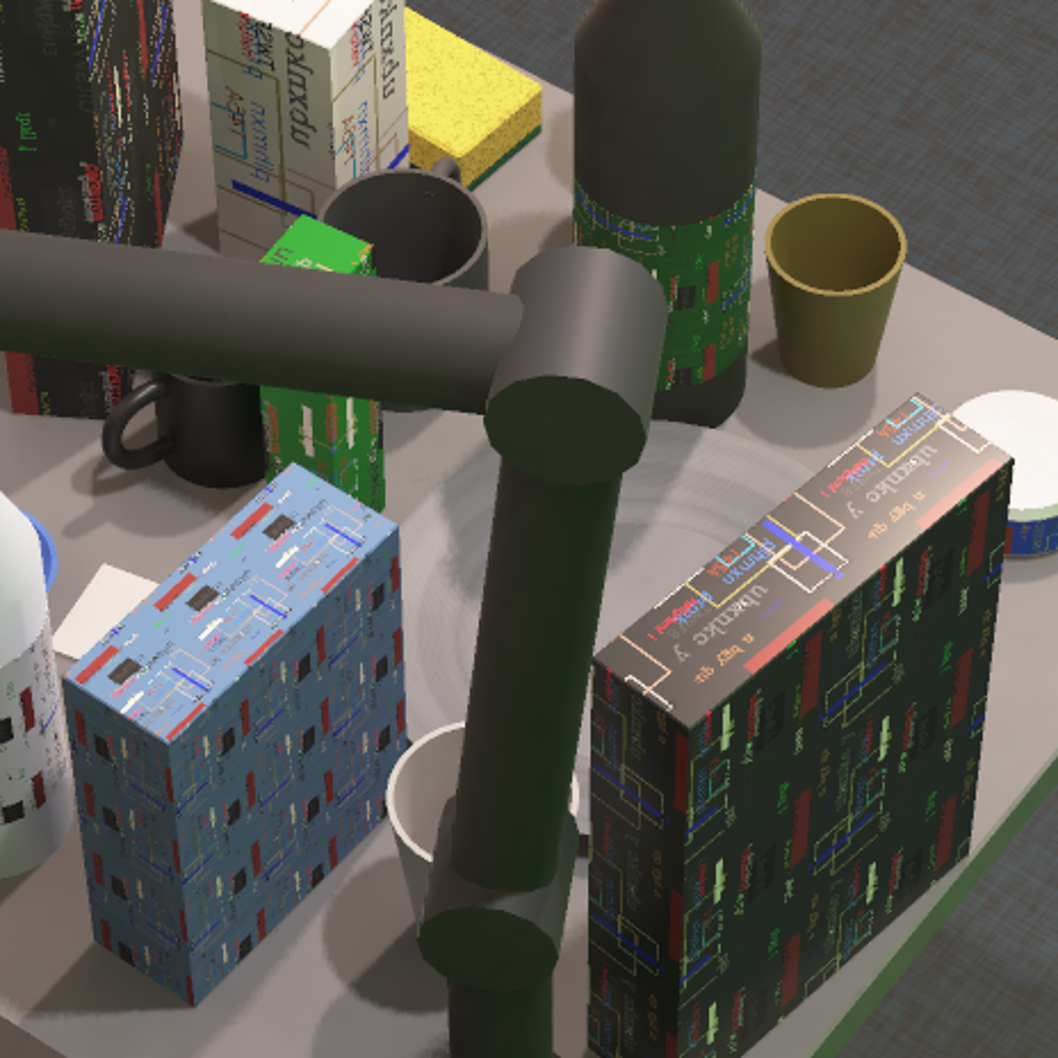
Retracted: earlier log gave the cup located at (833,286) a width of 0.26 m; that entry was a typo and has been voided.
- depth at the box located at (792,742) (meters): 1.94
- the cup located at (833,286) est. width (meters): 0.06
